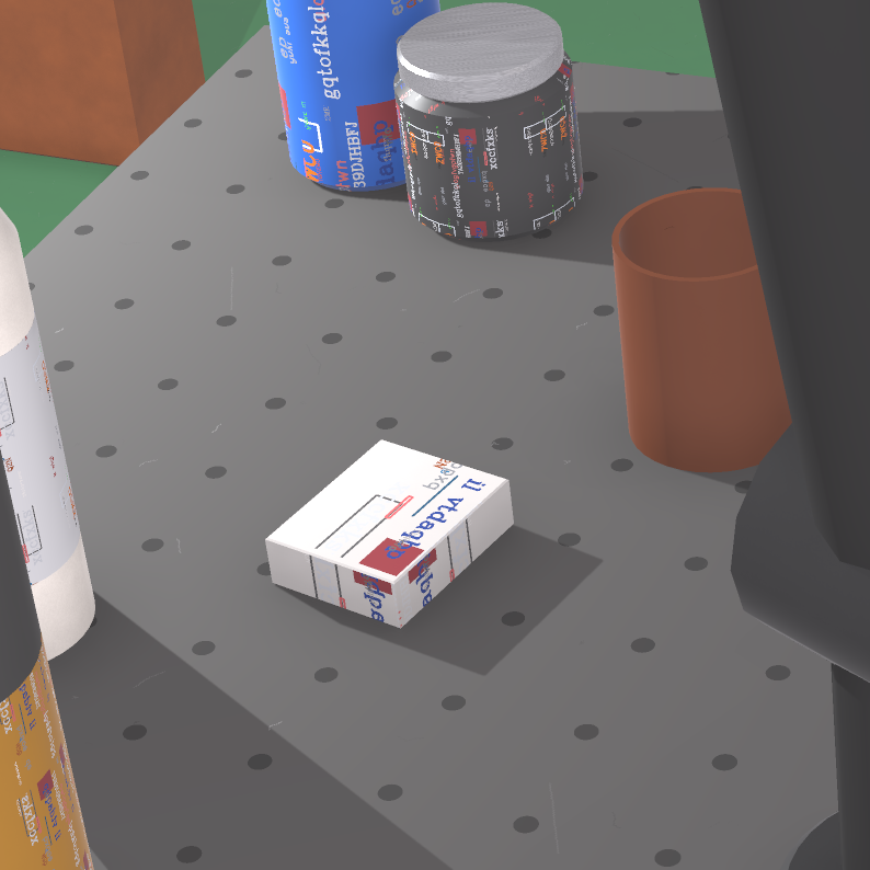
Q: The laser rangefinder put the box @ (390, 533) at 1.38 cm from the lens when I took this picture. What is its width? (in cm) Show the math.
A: 1.38 cm can't be right, so I'll go by the picture.
Depth ≈ 138.5 cm
Edges: (317, 598), (461, 465)
Size in pixels = √((461 − 317)² + (598 − 465)²) = 196 px
Focal length ≈ 3210 px
Actual size = depth × size in pixels / focal length = 138.5 × 196 / 3210 = 8.5 cm
